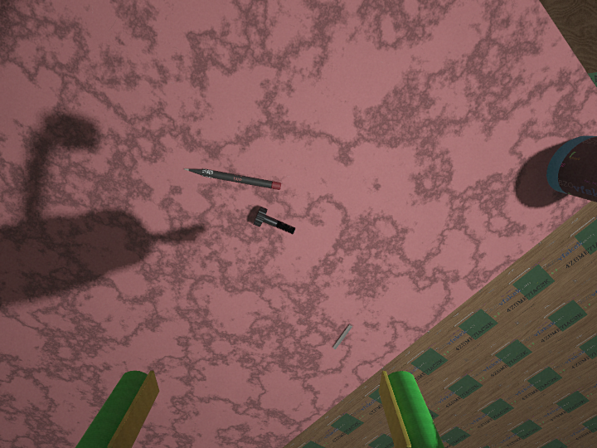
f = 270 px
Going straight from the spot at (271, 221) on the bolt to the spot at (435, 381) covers 75.9in.
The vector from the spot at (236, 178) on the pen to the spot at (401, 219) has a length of 8.4in.
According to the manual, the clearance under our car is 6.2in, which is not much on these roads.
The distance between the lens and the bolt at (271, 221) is 12.7in.
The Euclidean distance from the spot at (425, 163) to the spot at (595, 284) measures 74.9in.
